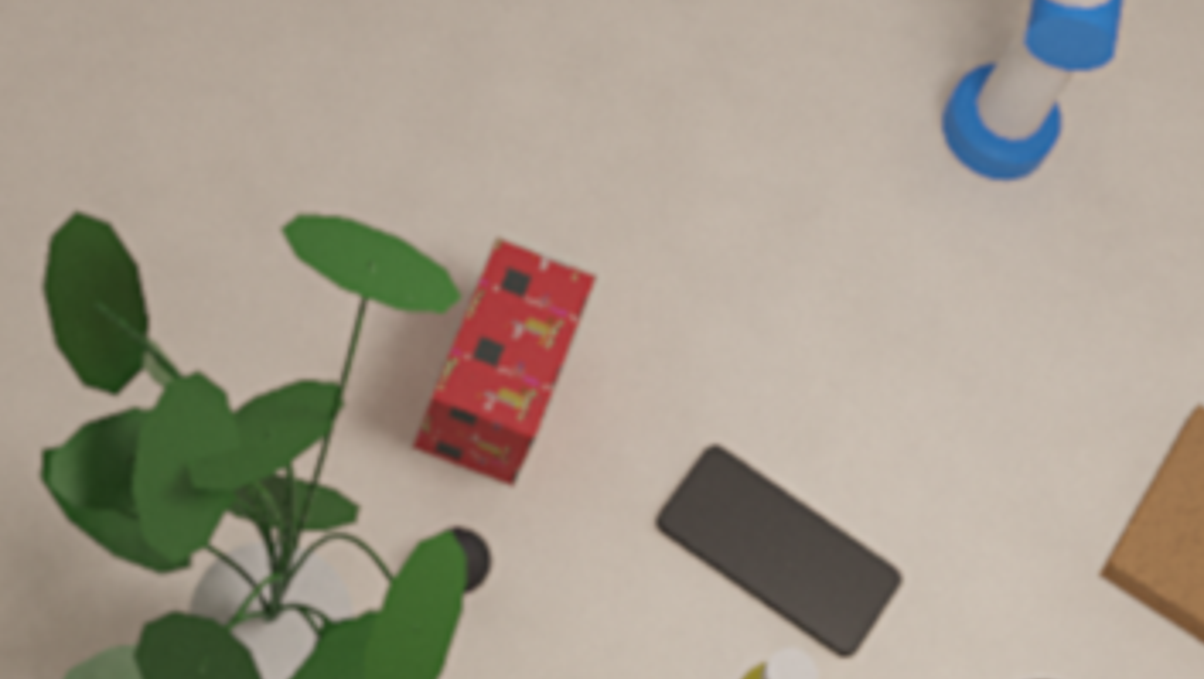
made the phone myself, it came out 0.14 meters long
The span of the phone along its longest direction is 0.14 meters.
